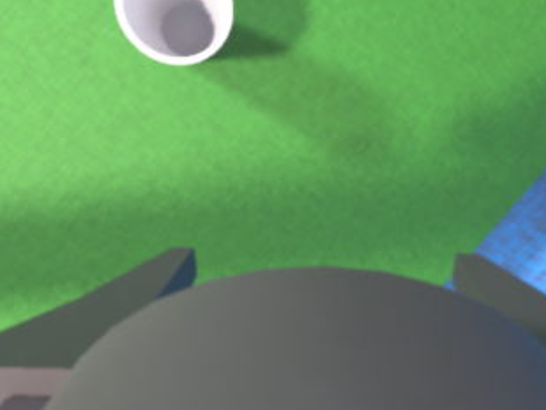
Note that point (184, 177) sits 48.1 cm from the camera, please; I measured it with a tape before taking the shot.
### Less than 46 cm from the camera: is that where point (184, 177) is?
no

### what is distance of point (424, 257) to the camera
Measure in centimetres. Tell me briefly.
Depth: 53.3 cm.

